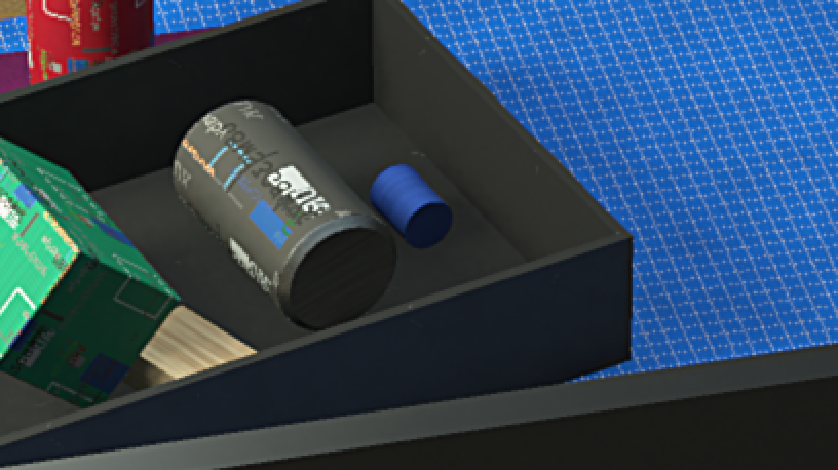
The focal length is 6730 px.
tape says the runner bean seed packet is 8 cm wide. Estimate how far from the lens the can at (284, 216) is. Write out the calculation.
True size ≈ 6.5 cm
Edges: (234, 259), (332, 171)
Size in pixels = sqrt((332 - 234)^2 + (259 - 171)^2) = 132 px
Depth = focal length * true size / size in pixels = 6730 * 6.5 / 132 = 331.4 cm
